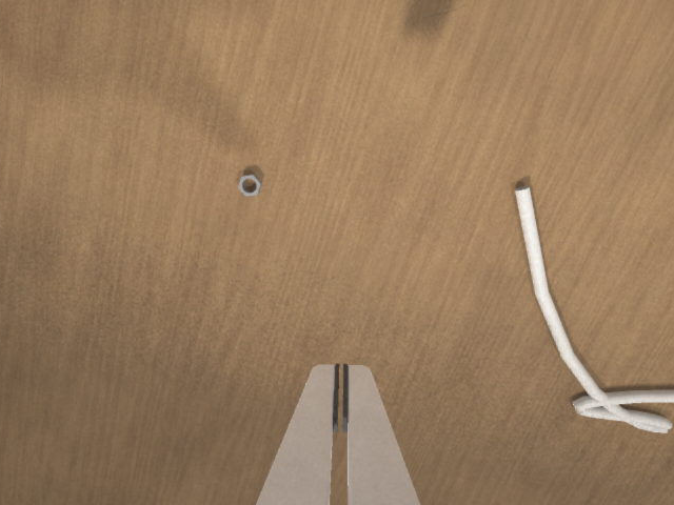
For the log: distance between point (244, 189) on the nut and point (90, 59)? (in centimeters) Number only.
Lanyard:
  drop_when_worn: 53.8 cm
8.8
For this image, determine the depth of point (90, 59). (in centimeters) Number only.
18.3
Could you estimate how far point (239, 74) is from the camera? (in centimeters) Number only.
18.4
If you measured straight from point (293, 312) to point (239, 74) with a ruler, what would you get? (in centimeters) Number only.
12.1
